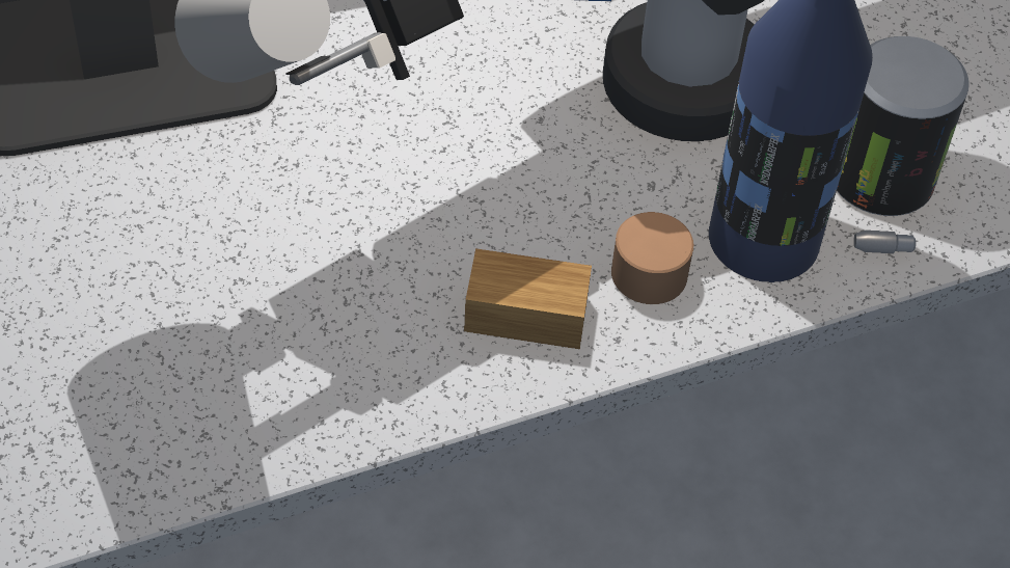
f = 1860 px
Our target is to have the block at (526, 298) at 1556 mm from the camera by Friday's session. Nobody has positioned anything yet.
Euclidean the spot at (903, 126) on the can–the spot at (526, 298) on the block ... 272 mm
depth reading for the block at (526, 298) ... 1197 mm
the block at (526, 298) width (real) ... 77 mm
